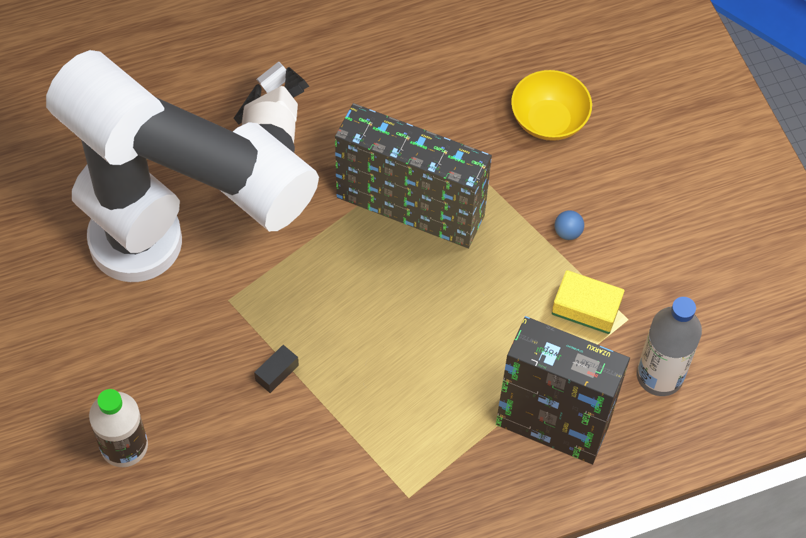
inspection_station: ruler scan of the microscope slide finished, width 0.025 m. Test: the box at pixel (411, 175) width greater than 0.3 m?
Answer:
no
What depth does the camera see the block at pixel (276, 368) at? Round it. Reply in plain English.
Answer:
Estimated at 2.3 m.
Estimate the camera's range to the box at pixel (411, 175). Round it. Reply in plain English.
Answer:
The depth is 2.3 m.
